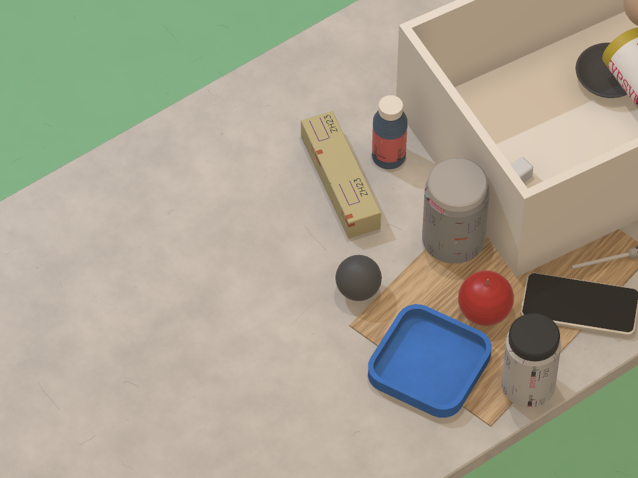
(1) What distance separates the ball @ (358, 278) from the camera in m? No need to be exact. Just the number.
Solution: 3.5
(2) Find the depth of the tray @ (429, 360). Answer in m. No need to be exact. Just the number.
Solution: 3.5
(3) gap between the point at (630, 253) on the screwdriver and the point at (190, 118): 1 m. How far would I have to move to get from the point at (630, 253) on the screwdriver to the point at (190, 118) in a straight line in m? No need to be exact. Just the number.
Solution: 1
